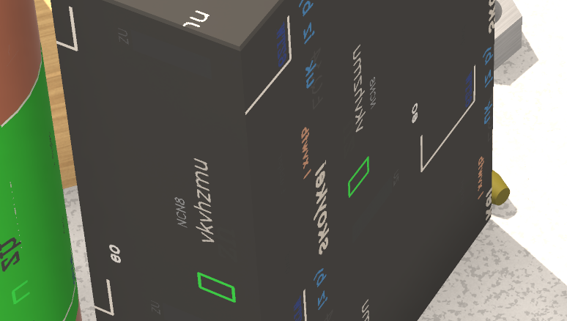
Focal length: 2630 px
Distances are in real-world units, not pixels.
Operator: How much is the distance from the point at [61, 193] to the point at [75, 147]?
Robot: A straight line from the point at [61, 193] to the point at [75, 147] would be 2.4 inches long.
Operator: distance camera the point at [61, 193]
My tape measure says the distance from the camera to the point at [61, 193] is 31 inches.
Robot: The point at [61, 193] is at a depth of 31 inches.
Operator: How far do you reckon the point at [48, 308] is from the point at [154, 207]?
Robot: Going straight from the point at [48, 308] to the point at [154, 207] covers 3 inches.
